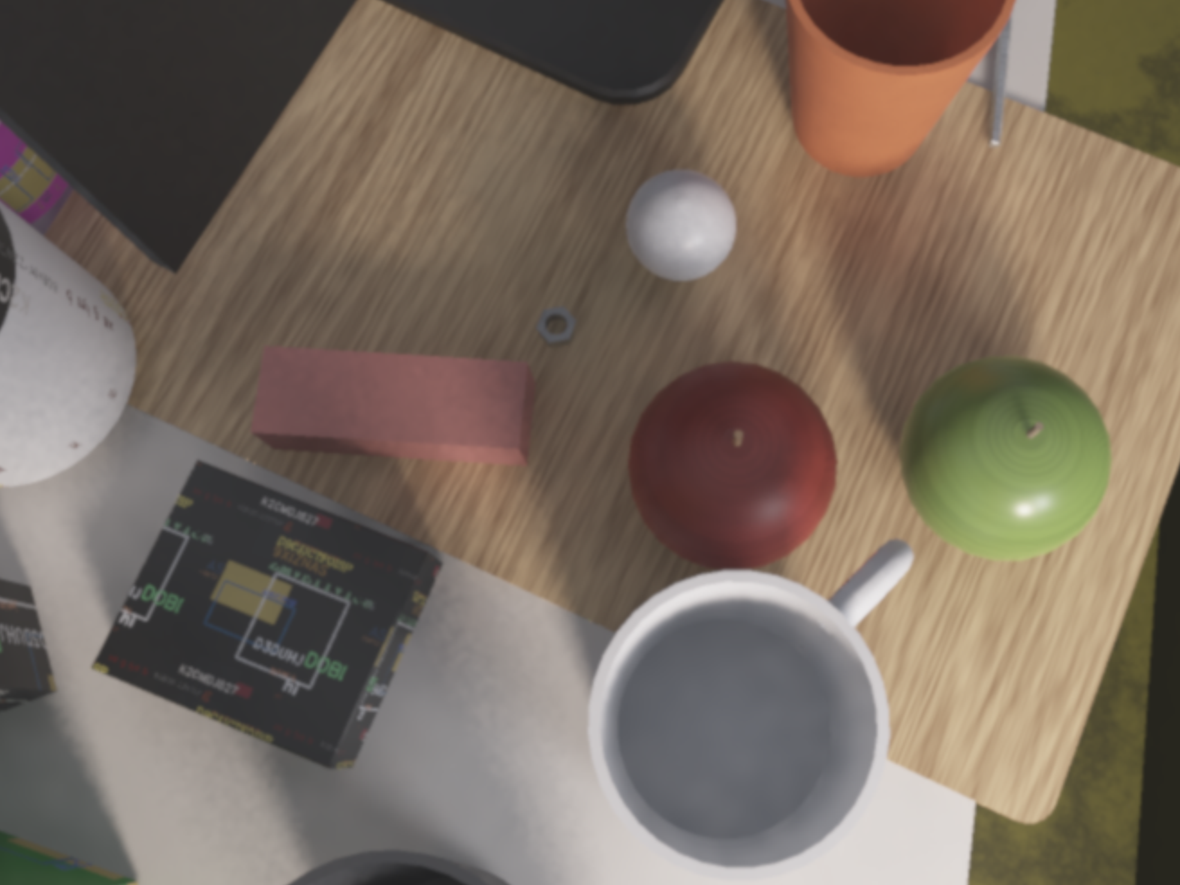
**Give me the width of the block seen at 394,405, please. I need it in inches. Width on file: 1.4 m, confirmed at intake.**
Roughly 1.4 inches. The 1.4 m figure must have the wrong number or unit.

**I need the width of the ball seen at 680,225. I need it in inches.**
The ball seen at 680,225: about 1.5 inches.

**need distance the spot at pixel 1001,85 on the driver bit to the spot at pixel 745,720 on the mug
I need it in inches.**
Somewhere around 10.3 inches.

